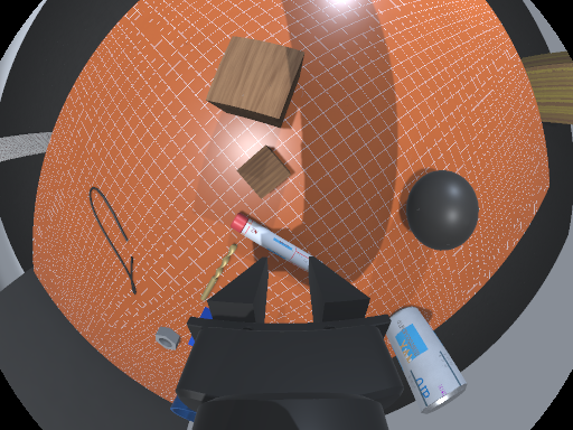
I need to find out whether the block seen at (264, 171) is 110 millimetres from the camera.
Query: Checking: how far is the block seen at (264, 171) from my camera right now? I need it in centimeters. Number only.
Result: 13.2
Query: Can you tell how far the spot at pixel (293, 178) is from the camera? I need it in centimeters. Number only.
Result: 16
